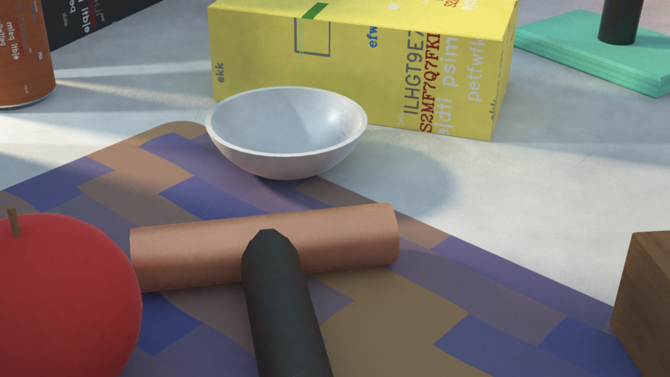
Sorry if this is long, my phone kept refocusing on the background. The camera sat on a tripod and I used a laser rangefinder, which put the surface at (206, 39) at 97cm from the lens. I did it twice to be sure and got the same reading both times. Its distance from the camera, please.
97cm, going by the figure you gave.
